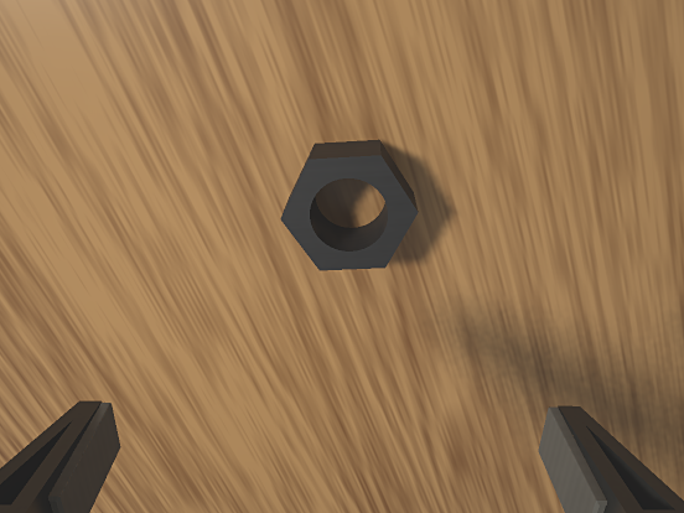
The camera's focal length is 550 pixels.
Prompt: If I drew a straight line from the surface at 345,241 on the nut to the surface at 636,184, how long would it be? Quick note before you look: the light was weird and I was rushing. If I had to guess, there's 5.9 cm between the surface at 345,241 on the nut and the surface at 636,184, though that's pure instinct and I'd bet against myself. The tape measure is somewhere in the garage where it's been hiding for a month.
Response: 8.5 cm

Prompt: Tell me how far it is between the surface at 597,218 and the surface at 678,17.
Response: 5.5 cm

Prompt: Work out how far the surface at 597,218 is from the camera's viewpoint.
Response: 16.2 cm

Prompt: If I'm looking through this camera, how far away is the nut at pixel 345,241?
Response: 15.7 cm

